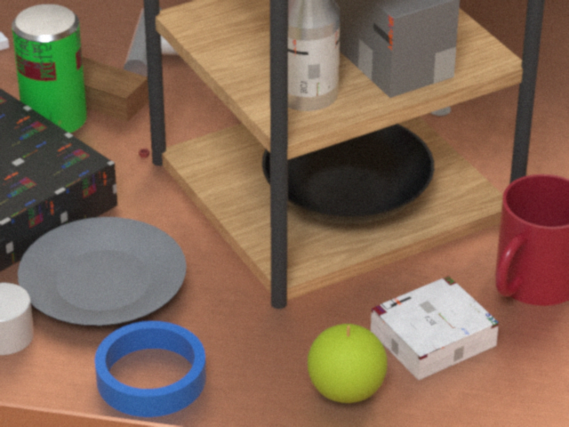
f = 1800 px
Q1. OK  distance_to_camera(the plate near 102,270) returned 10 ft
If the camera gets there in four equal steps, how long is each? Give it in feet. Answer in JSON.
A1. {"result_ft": 2.5}

